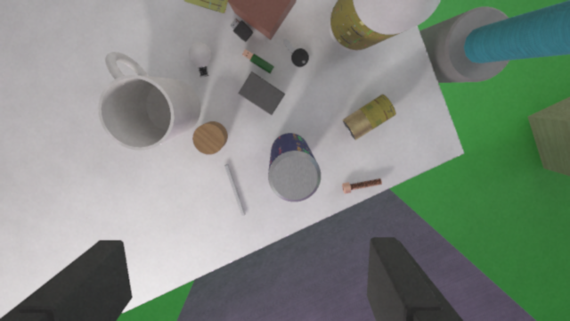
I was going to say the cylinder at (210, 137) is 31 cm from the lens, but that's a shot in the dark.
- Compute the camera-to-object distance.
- 40 cm.
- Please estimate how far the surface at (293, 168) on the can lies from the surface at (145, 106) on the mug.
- 24 cm.
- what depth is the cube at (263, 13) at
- 34 cm.
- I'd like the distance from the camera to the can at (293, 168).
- 30 cm.
